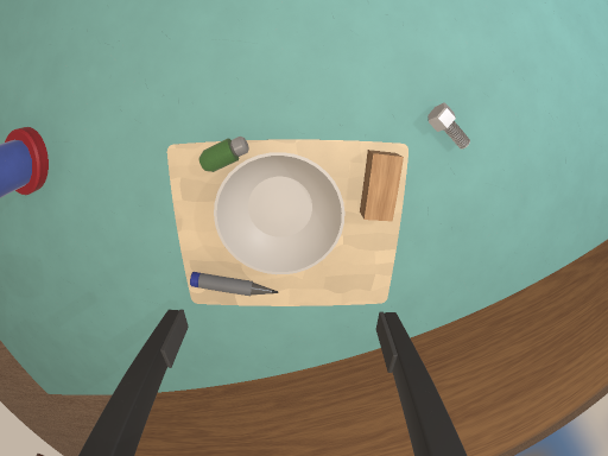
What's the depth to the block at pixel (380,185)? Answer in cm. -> Looks like 28.1 centimeters.
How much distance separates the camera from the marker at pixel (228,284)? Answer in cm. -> 32.9 centimeters.
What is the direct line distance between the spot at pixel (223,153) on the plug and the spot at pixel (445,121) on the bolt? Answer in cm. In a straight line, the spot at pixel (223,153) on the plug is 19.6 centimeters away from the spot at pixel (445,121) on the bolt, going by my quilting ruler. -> I get 19.6 centimeters.
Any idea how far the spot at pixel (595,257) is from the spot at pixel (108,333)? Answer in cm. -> It comes to 111.6 centimeters.
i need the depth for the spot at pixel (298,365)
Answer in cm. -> The camera is 37.4 centimeters from the spot at pixel (298,365).
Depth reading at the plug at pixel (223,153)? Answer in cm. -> The camera is 23.9 centimeters from the plug at pixel (223,153).
